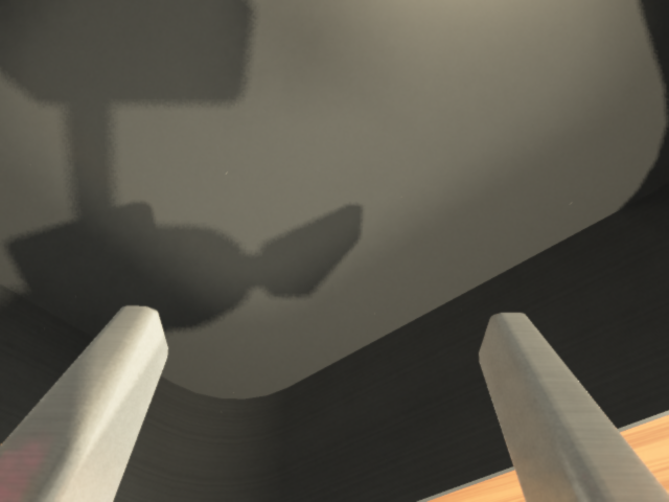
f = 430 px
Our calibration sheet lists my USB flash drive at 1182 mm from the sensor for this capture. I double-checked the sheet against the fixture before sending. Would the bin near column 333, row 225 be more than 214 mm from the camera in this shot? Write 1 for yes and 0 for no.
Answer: 0
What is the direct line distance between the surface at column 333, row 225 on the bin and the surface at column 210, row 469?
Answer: Roughly 143 mm.
